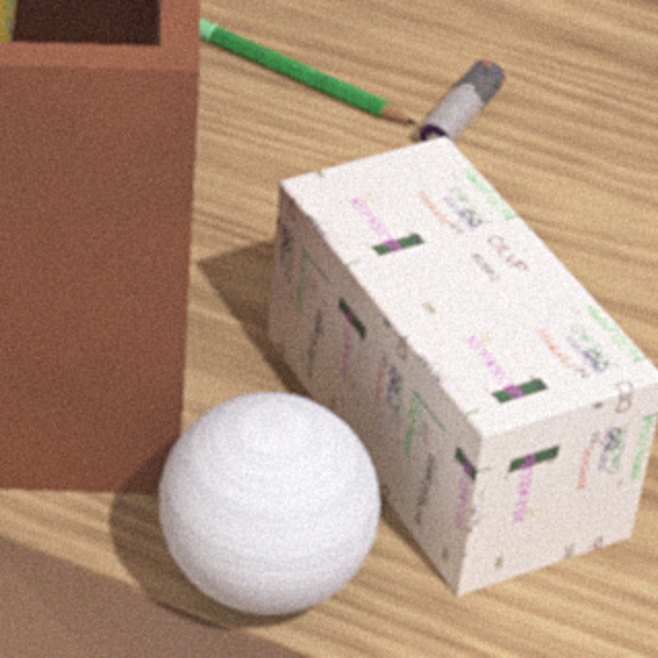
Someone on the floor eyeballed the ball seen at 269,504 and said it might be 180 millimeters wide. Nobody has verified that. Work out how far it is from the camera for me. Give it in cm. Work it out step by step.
True span ≈ 6.5 cm
Edges: (159, 503), (378, 503)
Span in pixels = 378 - 159 = 219 px
Focal length ≈ 2370 px
Distance = focal length × true span / span in pixels = 2370 × 6.5 / 219 = 70.3 cm
